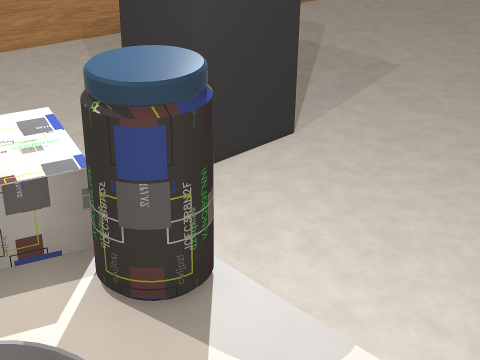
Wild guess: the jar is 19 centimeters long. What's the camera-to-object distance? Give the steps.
Actual size ≈ 16.2 cm
Opposite edges: (145, 45), (150, 300)
Size in the image = sqrt((150 - 145)^2 + (300 - 45)^2) = 255 px
Focal length ≈ 730 px
Distance = focal length * actual size / size in the image = 730 * 16.2 / 255 = 46.4 cm
